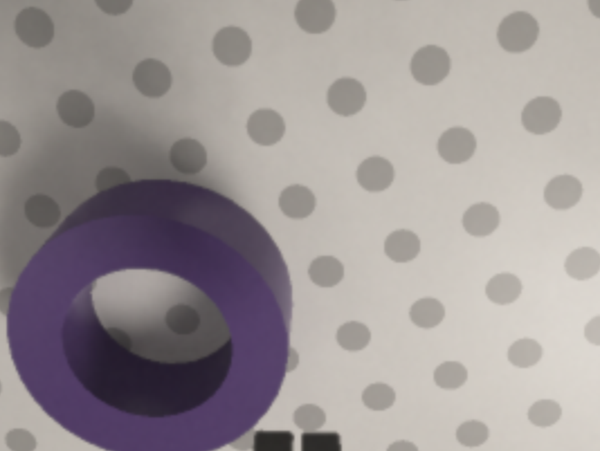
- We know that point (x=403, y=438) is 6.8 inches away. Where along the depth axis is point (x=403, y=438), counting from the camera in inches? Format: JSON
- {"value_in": 6.8}
